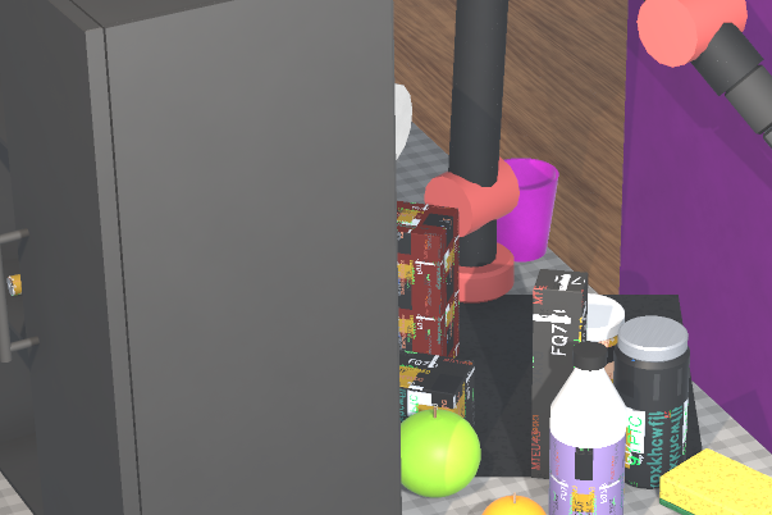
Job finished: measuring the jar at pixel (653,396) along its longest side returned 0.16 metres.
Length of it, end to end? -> 0.16 metres.
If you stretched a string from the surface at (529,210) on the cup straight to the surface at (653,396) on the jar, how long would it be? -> 0.46 metres.
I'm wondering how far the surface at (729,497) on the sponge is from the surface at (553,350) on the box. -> 0.2 metres.
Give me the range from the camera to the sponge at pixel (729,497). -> 2.28 metres.
